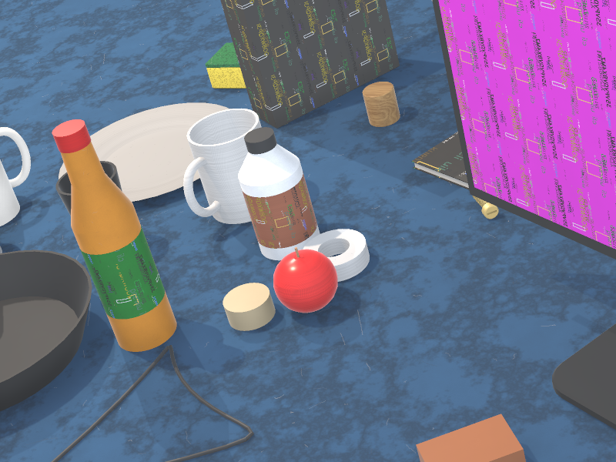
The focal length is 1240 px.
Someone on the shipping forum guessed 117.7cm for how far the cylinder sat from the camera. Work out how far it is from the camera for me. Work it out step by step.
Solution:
True span ≈ 5.2 cm
Edge pixels: (376, 82), (386, 126)
Span in pixels = √((386 − 376)² + (126 − 82)²) = 45 px
Depth = focal length × true span / span in pixels = 1240 × 5.2 / 45 = 143.3 cm
